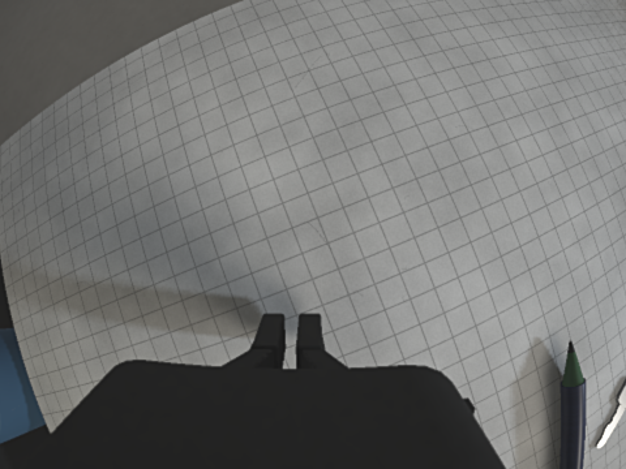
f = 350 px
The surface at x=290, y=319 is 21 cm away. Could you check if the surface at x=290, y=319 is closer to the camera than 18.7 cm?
no

